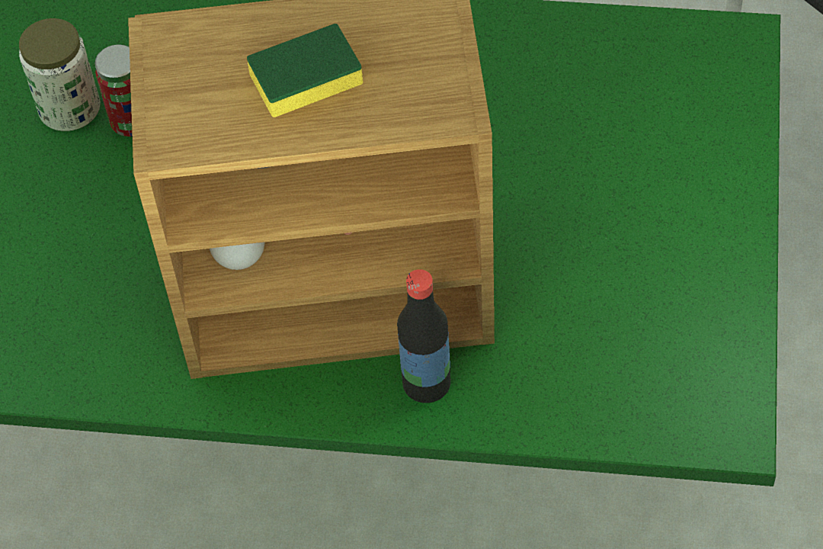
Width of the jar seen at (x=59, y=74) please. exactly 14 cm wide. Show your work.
Actual size = 14.0 cm, as given
There's nothing to calculate: the width is 14.0 cm.
